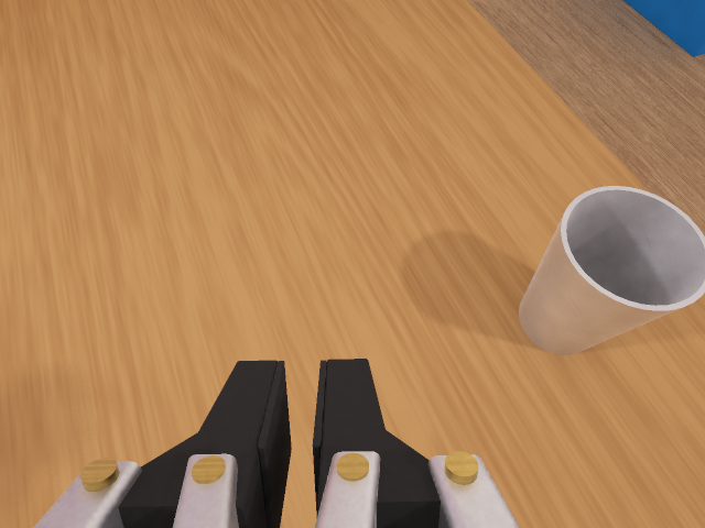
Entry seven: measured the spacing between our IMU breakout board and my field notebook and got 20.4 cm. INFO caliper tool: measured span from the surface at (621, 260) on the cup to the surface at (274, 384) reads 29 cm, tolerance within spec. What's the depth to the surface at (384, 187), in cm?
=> 40 cm
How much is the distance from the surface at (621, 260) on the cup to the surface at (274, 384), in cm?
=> 29 cm
